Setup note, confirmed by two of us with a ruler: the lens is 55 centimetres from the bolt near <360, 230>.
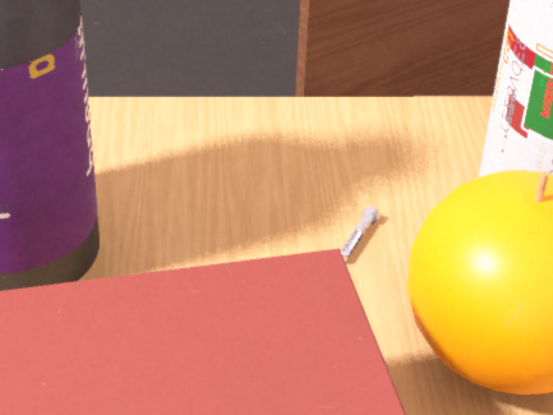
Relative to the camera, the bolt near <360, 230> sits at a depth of 55 centimetres.
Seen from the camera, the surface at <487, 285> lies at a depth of 43 centimetres.
